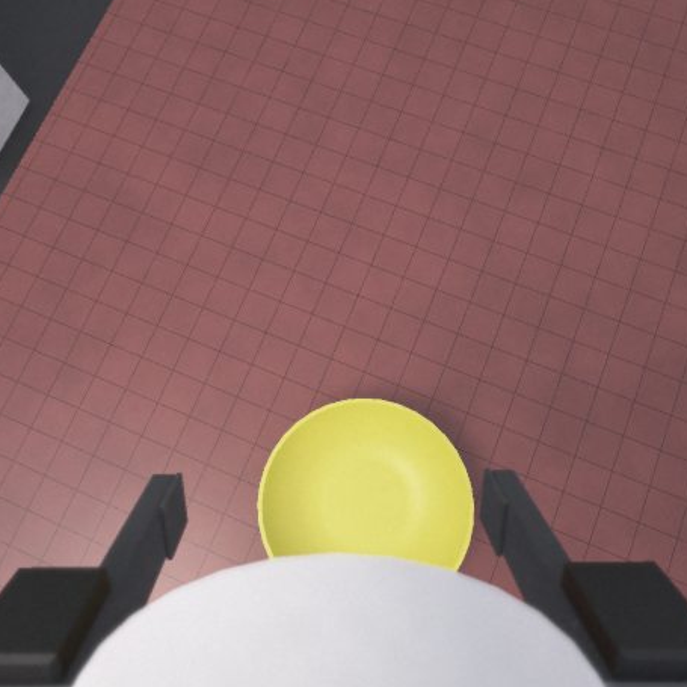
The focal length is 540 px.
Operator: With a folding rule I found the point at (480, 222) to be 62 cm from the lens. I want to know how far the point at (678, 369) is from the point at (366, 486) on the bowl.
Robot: 35.1 cm
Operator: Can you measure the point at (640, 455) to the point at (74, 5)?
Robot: 249.3 cm
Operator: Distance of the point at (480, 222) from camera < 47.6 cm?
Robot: no
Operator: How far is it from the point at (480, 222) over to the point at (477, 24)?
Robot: 26.2 cm
